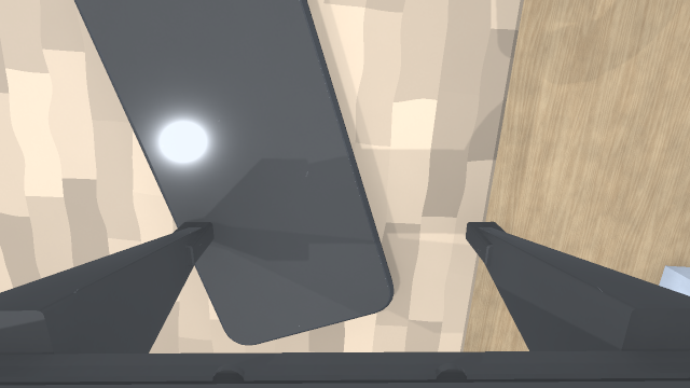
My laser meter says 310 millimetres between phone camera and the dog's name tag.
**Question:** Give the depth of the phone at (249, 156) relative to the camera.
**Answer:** roughly 131 millimetres

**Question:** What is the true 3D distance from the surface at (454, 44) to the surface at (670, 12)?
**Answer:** roughly 1023 millimetres

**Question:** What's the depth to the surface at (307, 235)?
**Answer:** roughly 138 millimetres

